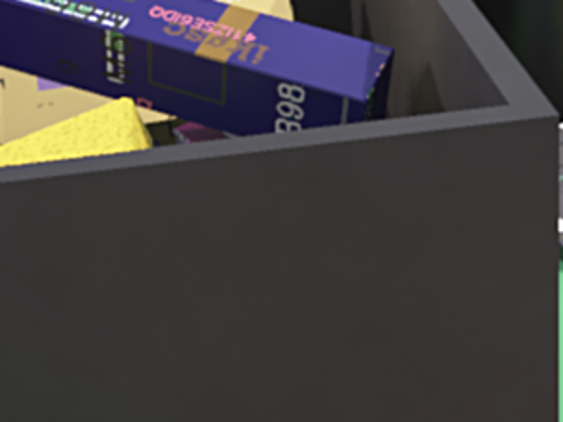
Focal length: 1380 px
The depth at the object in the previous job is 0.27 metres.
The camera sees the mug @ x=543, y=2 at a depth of 0.78 metres.
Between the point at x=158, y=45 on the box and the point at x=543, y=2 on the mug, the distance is 0.3 metres.
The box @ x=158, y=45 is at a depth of 0.57 metres.
